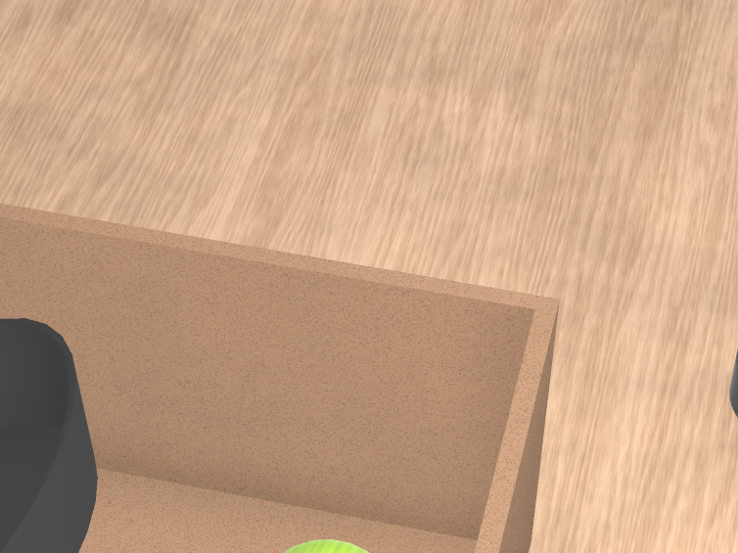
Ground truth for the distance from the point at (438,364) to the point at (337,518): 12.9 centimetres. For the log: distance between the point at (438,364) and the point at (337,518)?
I get 12.9 centimetres.
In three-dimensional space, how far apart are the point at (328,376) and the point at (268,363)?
It comes to 3 centimetres.
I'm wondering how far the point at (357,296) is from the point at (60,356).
16.7 centimetres
